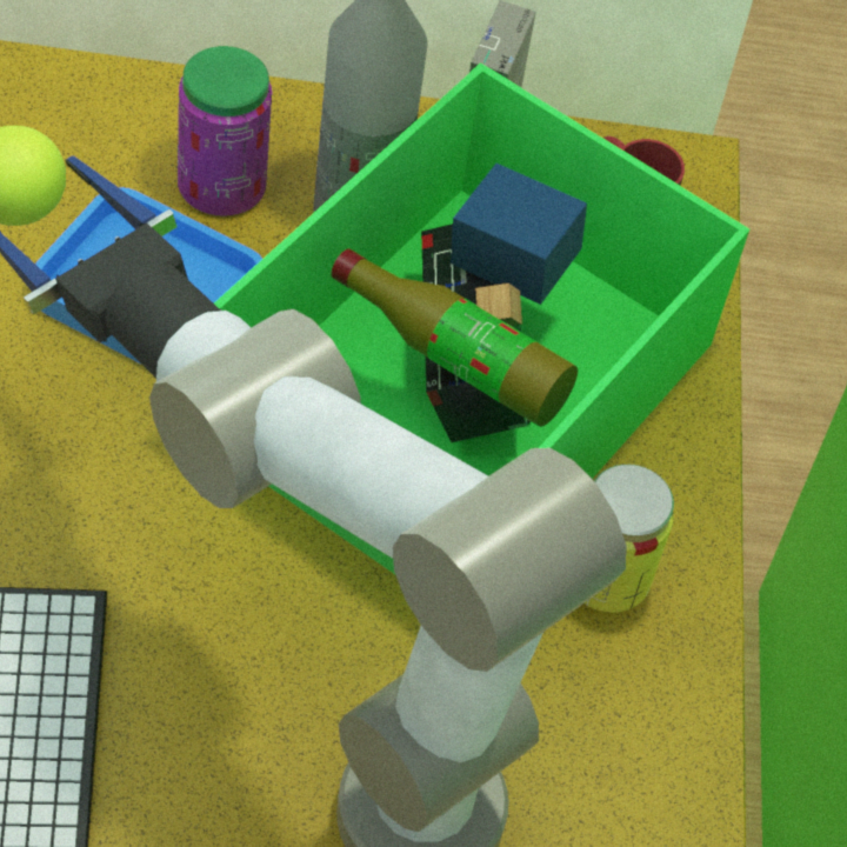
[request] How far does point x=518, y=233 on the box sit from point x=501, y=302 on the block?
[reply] 7 cm
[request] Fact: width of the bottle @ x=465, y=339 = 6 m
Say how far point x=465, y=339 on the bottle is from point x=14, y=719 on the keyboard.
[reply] 48 cm
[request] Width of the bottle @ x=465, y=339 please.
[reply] 6 m can't be right. It looks like about 6 cm.
